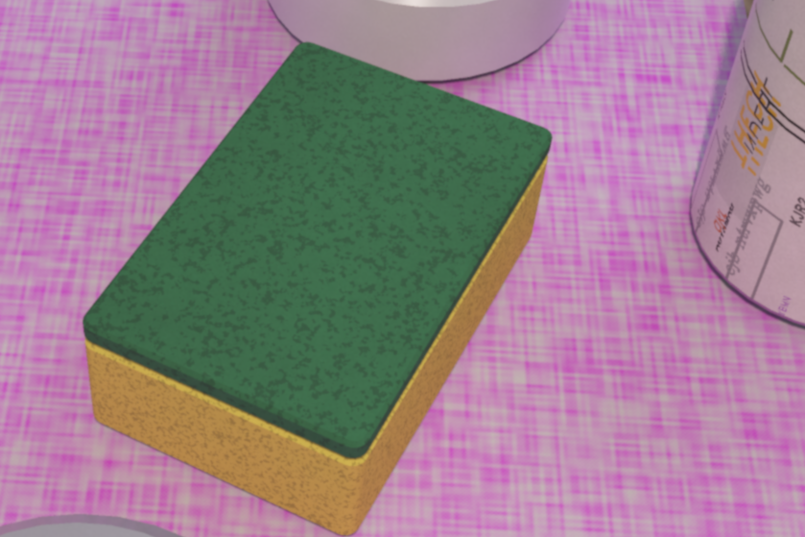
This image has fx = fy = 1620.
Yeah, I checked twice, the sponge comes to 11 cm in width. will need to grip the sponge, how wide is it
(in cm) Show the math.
Real span = 11.0 cm (your figure)
Answer: 11.0 cm
